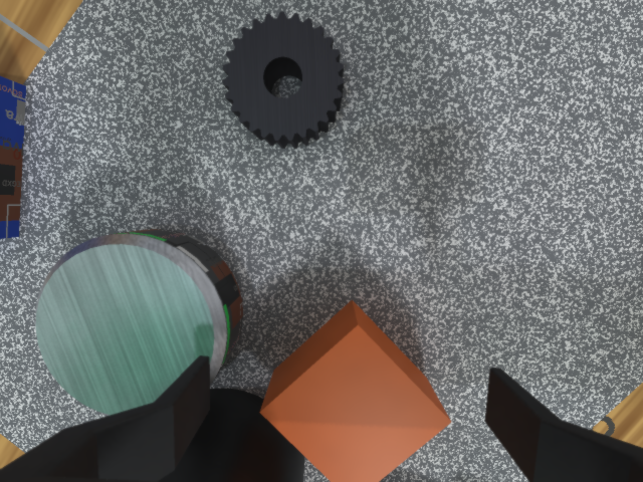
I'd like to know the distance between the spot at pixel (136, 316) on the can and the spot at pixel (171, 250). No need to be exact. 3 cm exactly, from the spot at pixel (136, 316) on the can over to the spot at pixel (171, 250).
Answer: 3 cm
